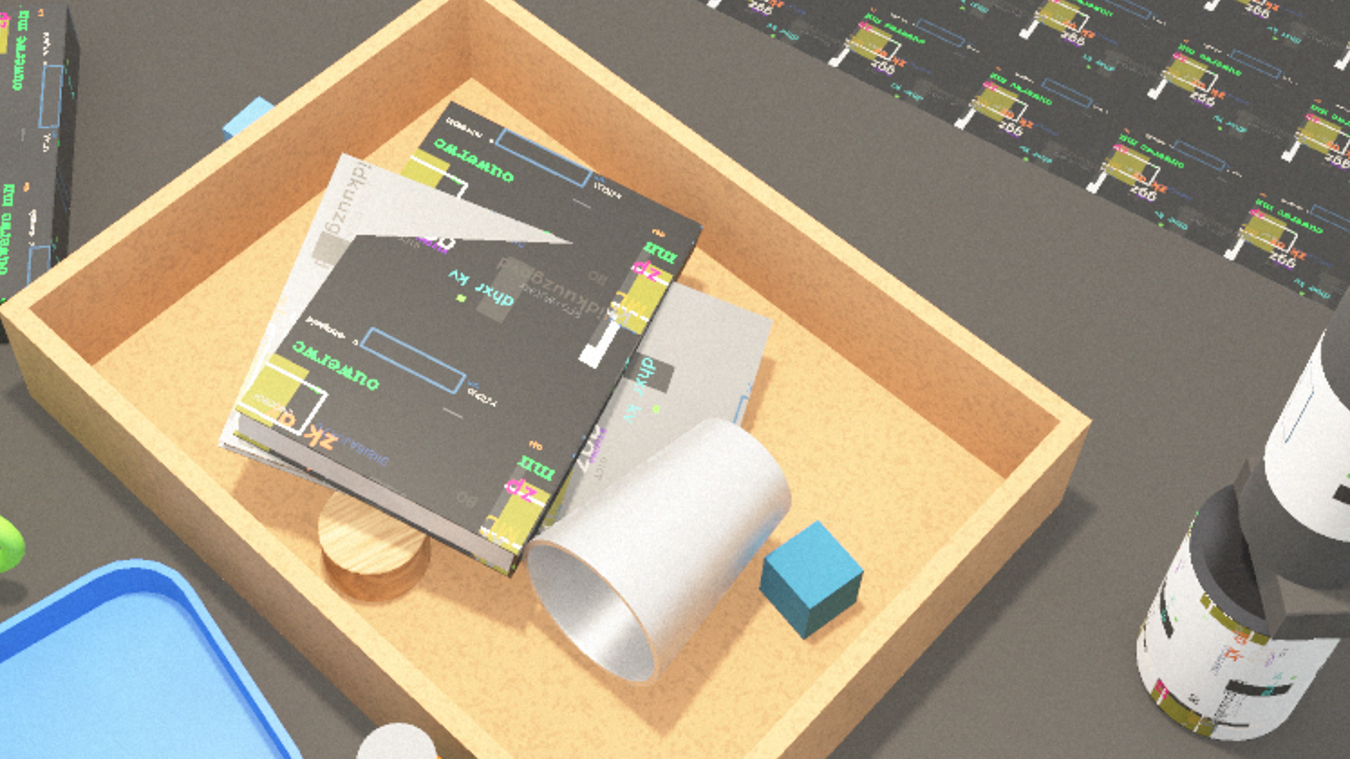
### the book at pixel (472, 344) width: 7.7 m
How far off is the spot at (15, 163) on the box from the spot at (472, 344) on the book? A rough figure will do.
Approx. 0.27 m.

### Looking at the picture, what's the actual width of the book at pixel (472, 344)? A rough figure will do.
7.7 m can't be right. It looks like about 0.14 m.

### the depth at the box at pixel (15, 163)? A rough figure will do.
Approx. 1.05 m.

